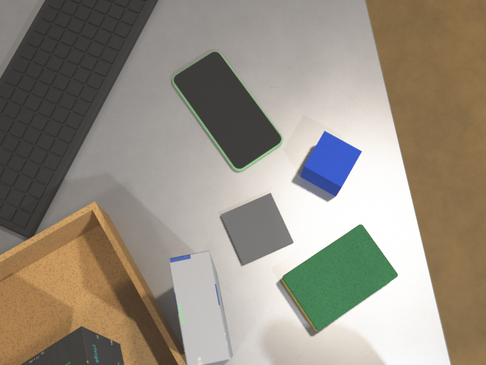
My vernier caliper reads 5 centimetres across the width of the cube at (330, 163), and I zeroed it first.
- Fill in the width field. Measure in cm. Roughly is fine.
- You said it's 5 centimetres.
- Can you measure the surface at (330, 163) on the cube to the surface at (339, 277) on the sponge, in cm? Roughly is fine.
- It comes to 13 centimetres.
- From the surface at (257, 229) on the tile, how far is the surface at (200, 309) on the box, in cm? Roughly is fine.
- Straight line: 22 centimetres.
